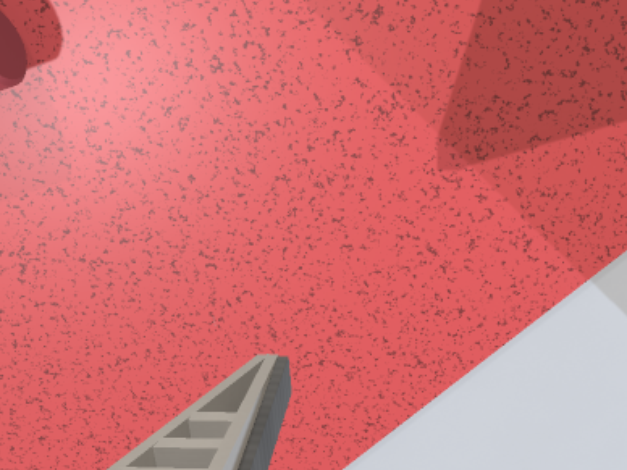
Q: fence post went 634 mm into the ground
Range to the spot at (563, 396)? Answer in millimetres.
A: 188 mm.
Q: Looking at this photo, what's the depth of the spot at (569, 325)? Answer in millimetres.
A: 178 mm.
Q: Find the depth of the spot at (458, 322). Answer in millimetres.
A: 180 mm.
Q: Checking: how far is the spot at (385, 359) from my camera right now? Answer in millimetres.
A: 188 mm.
